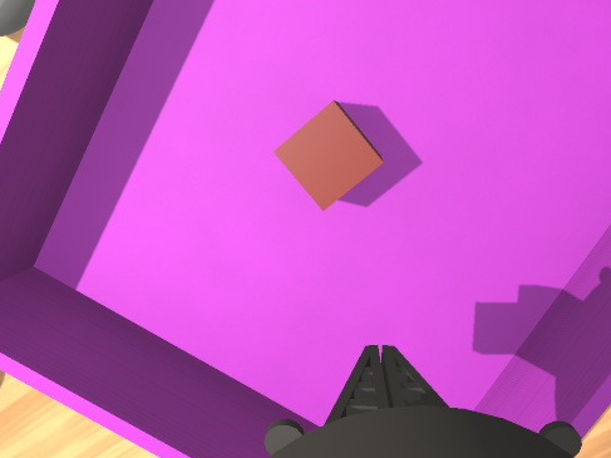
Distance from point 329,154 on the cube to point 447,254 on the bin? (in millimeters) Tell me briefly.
Roughly 76 millimeters in a straight line.
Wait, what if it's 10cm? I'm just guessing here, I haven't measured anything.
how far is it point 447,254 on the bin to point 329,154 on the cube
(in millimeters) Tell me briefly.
Looks like 76 millimeters.
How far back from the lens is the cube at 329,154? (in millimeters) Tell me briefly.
Close to 187 millimeters.
